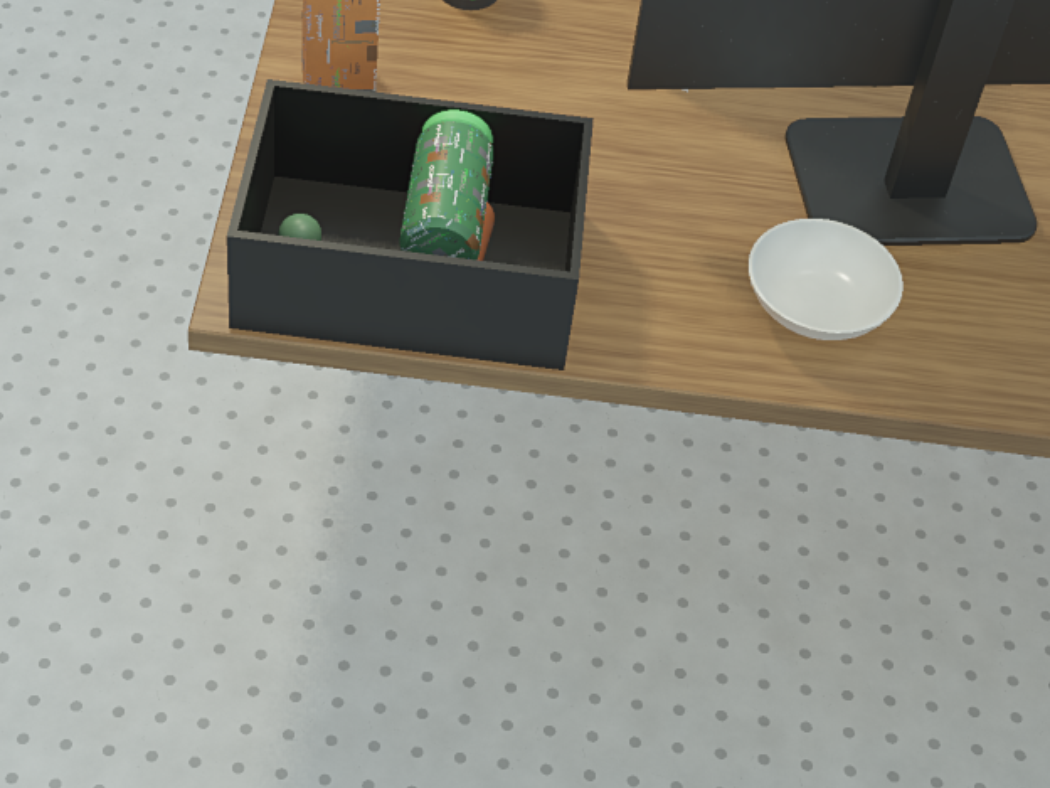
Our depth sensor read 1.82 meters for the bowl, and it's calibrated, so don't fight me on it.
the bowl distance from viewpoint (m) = 1.82
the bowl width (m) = 0.13
